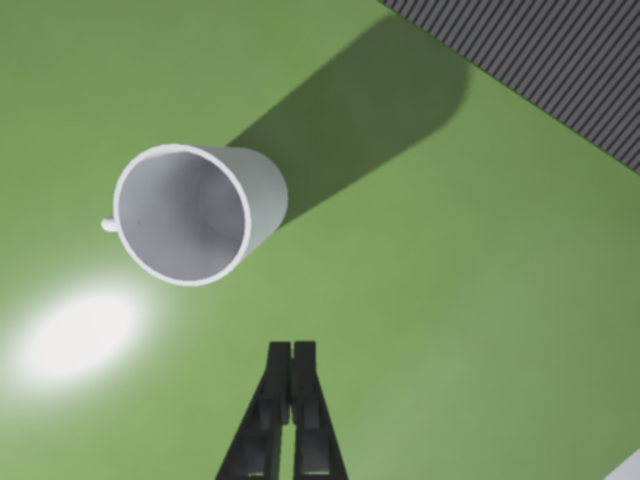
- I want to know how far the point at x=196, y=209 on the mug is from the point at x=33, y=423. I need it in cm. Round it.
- 35 centimeters.
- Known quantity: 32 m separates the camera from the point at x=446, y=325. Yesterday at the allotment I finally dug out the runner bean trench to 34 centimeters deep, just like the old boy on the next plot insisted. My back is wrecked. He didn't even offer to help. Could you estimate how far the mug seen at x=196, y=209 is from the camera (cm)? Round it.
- 31 centimeters.
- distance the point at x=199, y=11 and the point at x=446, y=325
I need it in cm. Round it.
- 35 centimeters.
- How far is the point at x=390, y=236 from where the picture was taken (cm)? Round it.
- 31 centimeters.
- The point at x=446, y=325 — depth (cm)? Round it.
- About 32 centimeters, going by the photo. Is 32 m a typo?
